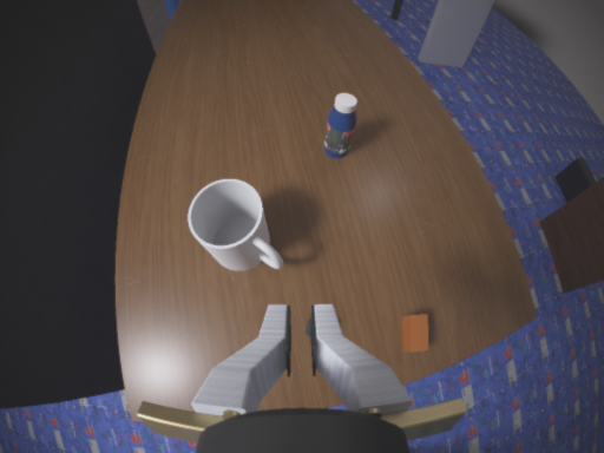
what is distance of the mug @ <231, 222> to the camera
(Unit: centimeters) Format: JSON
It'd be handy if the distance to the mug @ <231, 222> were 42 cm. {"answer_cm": 38.2}
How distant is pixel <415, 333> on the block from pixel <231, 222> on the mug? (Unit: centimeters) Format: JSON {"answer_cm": 29.7}
